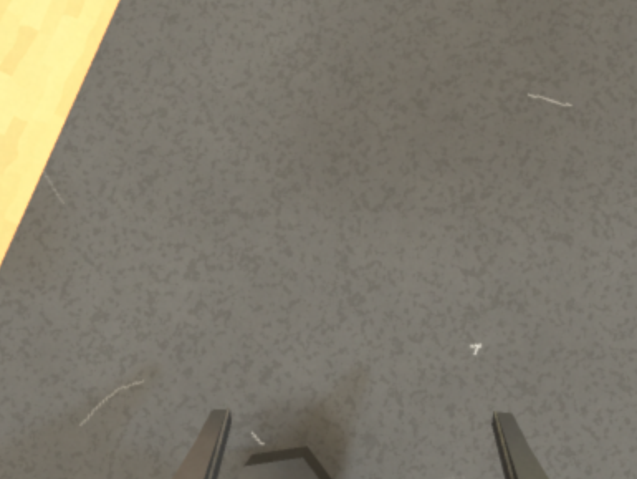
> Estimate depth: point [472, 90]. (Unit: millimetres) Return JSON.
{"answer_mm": 219}
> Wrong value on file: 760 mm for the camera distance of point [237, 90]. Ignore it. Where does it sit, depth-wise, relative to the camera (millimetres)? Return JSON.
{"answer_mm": 224}
